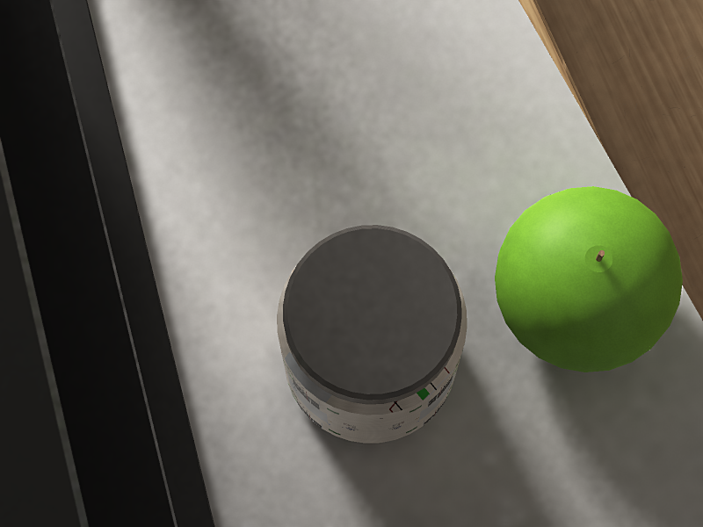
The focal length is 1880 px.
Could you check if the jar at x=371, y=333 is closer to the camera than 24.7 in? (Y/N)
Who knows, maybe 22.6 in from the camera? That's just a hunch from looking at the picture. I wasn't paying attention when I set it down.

N.

